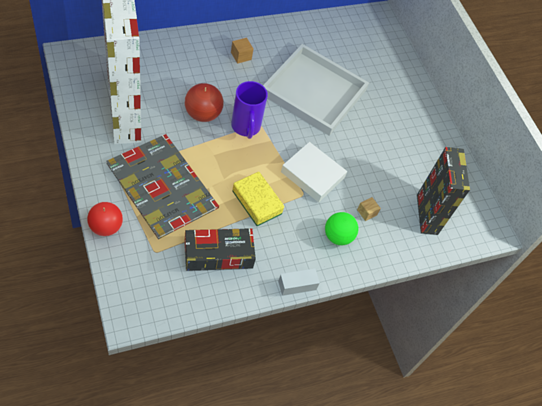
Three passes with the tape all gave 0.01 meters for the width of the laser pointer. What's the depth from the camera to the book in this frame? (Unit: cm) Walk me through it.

Actual size ≈ 14.1 cm
Opposite edges: (133, 203), (189, 166)
Size in pixels = √((189 − 133)² + (203 − 166)²) = 67 px
Focal length ≈ 710 px
Depth = focal length × actual size ÷ size in pixels = 710 × 14.1 ÷ 67 = 149.4 cm
